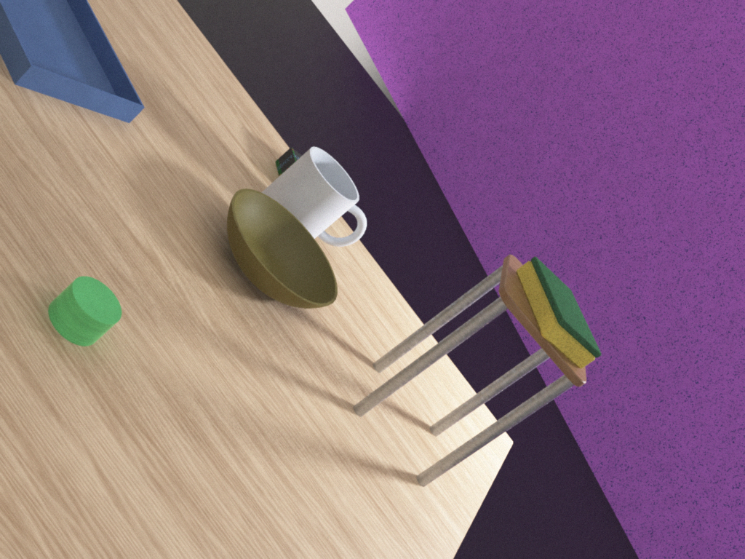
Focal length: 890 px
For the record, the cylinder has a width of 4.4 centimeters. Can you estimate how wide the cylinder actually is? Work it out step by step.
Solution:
Physical size = 4.4 cm (as stated)
No estimate is needed, so the answer is 4.4 cm.
